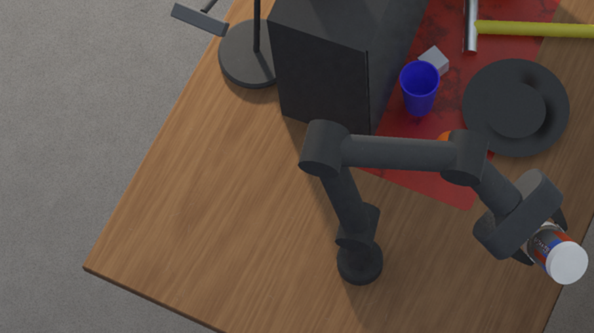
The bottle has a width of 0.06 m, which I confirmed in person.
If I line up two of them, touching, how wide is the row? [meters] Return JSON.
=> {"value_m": 0.12}
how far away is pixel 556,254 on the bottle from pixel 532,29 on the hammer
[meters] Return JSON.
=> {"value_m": 0.61}
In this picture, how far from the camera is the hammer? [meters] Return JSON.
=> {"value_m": 2.84}
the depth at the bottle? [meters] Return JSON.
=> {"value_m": 2.33}
